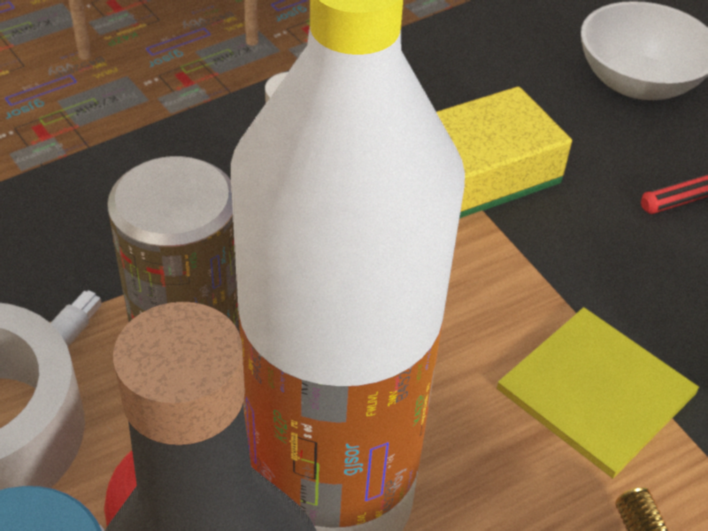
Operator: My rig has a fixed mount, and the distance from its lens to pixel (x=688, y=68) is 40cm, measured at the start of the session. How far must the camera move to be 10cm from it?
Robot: 30cm
